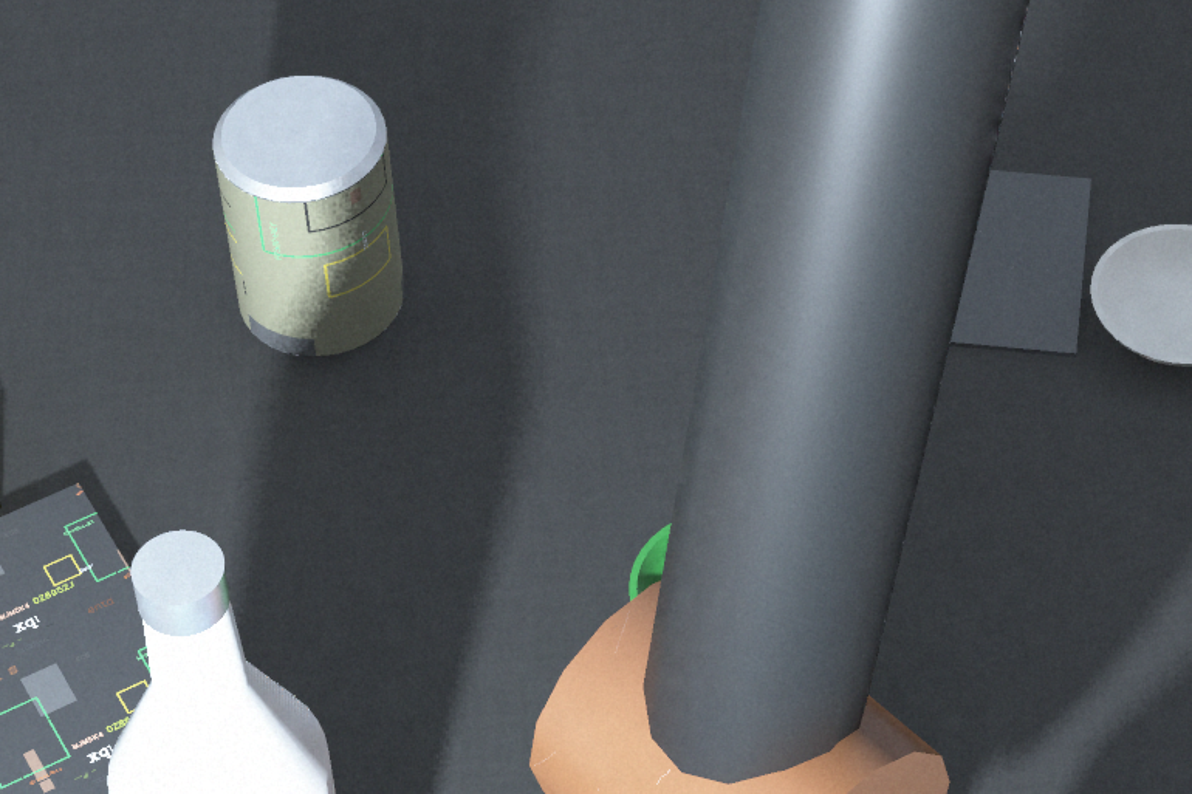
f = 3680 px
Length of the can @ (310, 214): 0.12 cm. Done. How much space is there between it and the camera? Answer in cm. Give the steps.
0.12 cm can't be right, so I'll go by the picture.
Actual size ≈ 12.5 cm
Opposite edges: (289, 78), (335, 353)
Size in pixels = sqrt((335 - 289)^2 + (353 - 78)^2) = 279 px
Distance = focal length * actual size / size in pixels = 3680 * 12.5 / 279 = 164.9 cm
